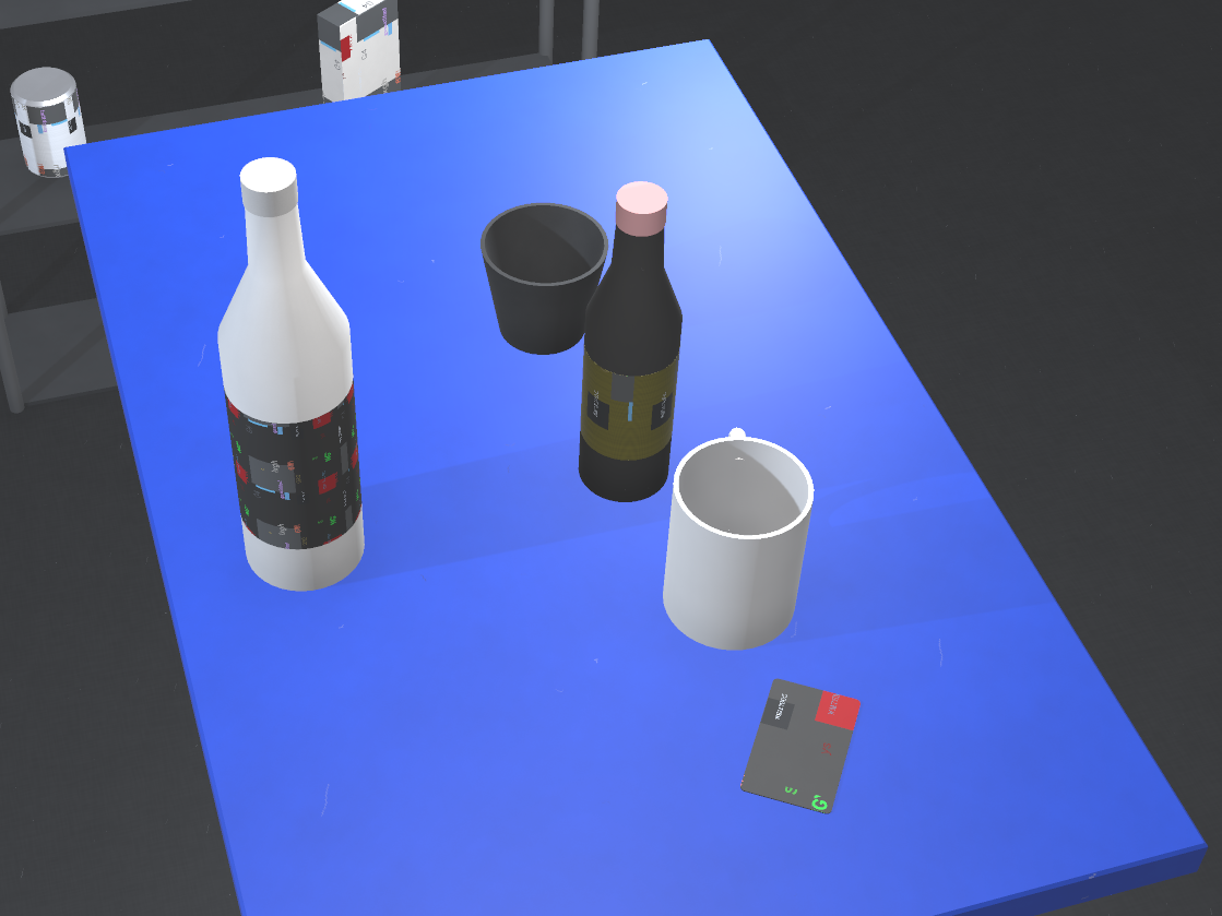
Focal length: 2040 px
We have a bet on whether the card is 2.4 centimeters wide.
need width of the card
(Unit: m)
0.053
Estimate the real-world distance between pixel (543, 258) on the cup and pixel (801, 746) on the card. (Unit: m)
0.427
